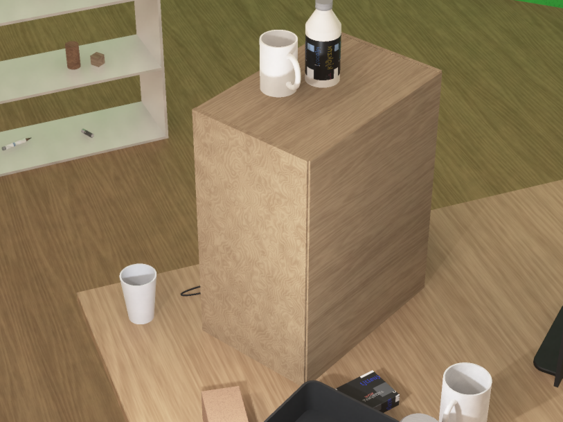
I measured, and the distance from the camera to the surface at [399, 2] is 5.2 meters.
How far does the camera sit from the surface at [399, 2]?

5.2 meters

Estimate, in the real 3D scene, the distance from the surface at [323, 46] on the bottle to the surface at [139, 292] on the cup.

0.61 meters

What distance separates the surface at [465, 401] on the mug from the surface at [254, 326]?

0.42 meters

